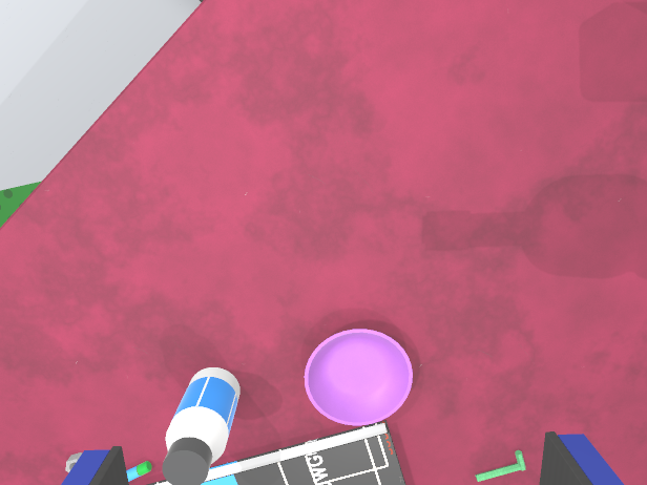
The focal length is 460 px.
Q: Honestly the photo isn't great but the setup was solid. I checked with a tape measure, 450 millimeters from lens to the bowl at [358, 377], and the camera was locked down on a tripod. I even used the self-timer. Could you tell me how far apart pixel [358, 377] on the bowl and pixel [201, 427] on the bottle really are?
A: 155 millimeters
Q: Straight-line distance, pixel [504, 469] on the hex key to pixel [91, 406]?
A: It comes to 423 millimeters.
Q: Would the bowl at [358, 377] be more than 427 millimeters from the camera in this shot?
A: Yes.
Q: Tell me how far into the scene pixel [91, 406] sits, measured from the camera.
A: The depth is 458 millimeters.
